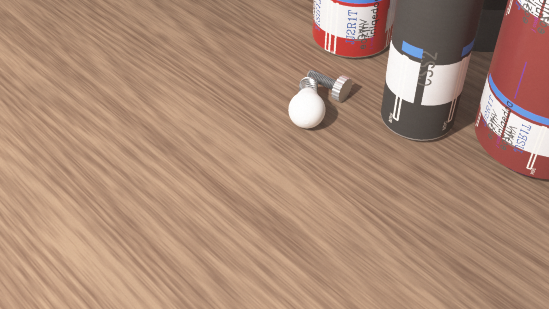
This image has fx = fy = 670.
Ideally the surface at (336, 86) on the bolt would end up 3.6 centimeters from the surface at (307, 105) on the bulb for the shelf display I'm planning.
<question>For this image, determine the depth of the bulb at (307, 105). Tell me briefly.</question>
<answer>The camera is 46.9 centimeters from the bulb at (307, 105).</answer>
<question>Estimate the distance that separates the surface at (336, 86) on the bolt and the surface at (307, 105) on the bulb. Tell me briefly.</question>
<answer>Estimated: 3.9 centimeters.</answer>
